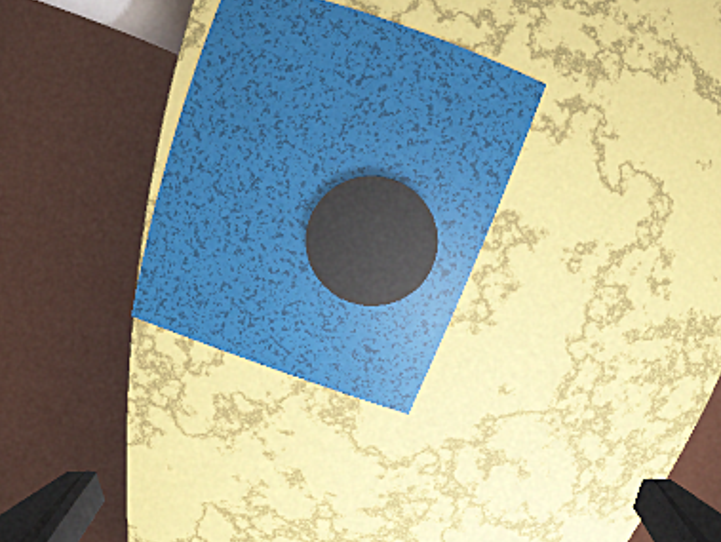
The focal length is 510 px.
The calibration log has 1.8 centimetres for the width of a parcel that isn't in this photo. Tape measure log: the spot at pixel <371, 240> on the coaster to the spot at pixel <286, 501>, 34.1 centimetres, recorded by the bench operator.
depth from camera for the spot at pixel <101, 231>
About 175.9 centimetres.
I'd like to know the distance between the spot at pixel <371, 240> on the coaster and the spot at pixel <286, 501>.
34.1 centimetres.
